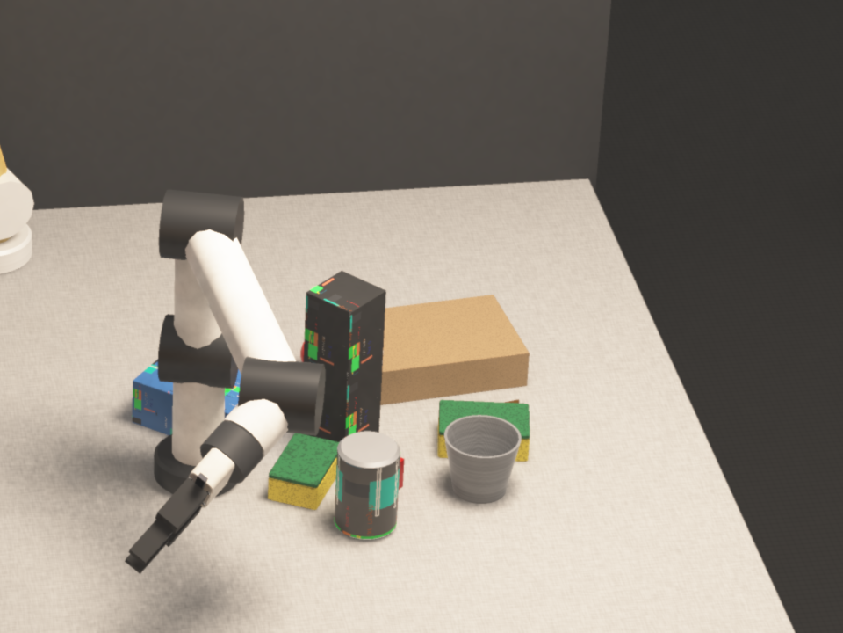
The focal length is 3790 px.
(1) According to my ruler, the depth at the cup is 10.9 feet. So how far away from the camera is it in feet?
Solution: 10.9 feet
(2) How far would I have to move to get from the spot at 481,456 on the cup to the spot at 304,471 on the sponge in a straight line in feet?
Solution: 0.5 feet
